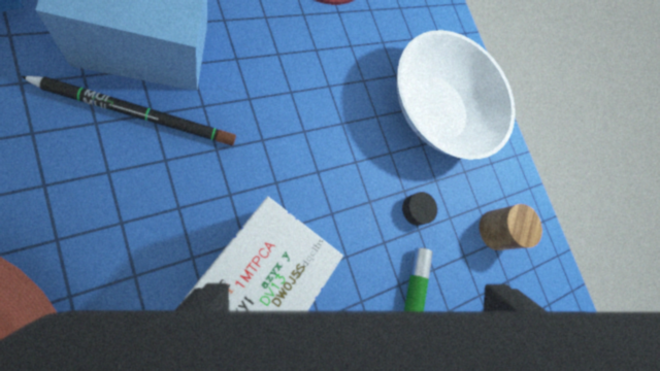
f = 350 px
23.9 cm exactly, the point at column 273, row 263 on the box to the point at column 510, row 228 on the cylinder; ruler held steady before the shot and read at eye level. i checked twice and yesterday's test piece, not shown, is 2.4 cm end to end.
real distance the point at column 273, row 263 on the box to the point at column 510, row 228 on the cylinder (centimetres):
23.9
